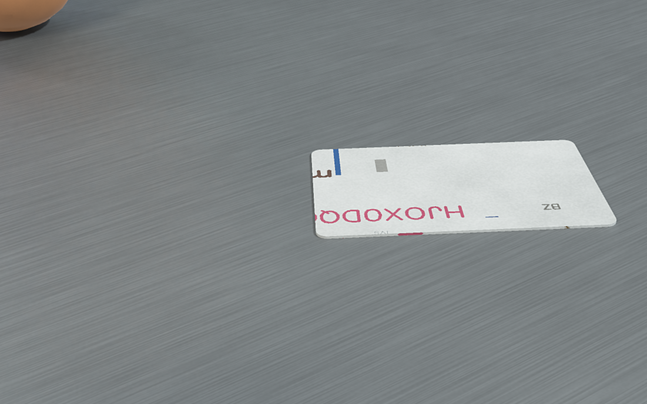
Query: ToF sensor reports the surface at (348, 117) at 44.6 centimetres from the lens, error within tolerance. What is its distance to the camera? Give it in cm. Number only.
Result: 44.6
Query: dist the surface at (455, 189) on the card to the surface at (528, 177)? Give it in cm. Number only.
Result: 3.1
